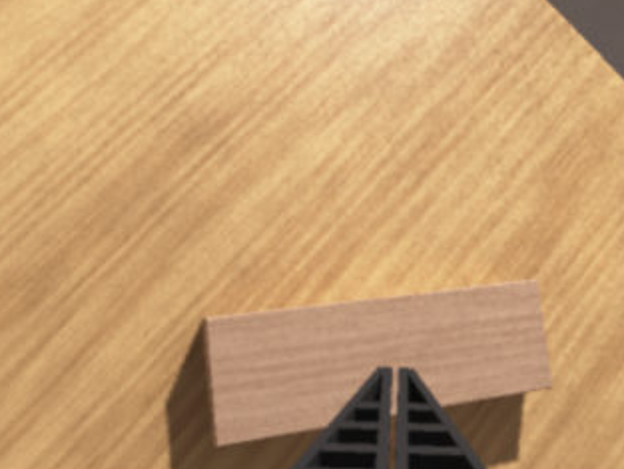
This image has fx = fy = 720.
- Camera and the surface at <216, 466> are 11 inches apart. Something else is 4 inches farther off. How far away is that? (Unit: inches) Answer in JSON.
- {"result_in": 15}
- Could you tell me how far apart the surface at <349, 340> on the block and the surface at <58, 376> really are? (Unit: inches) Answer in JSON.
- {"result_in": 4}
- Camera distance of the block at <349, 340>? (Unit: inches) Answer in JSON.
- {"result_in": 11}
